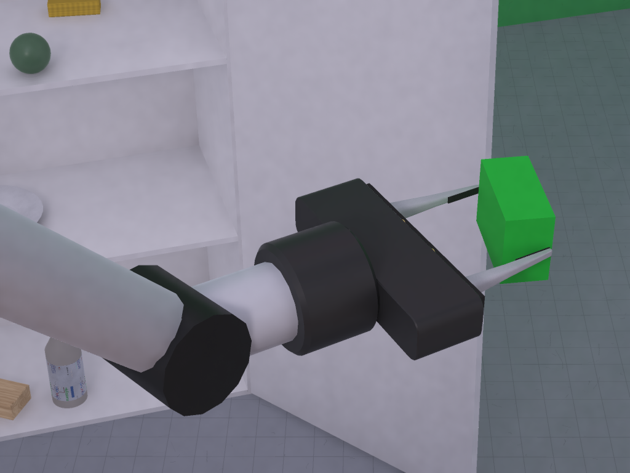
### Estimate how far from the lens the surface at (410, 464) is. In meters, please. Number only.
2.191

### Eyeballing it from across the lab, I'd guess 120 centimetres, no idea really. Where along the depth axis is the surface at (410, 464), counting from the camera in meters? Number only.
2.191

